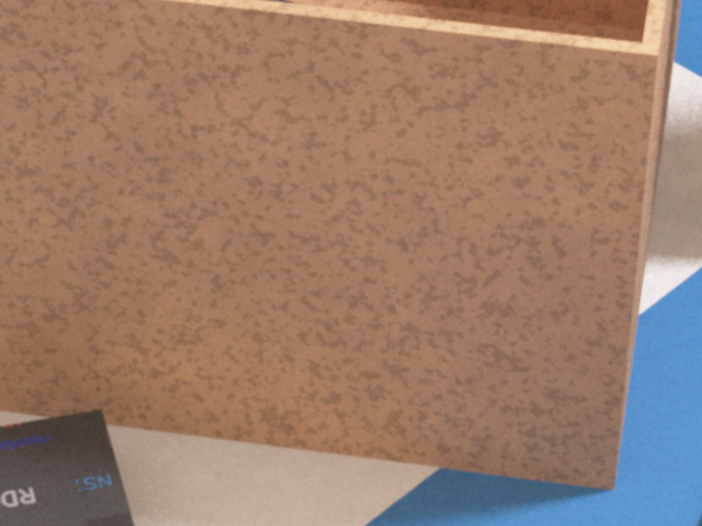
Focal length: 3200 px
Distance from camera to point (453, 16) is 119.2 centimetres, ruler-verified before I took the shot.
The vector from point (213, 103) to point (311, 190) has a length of 4.1 centimetres.
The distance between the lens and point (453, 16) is 119.2 centimetres.
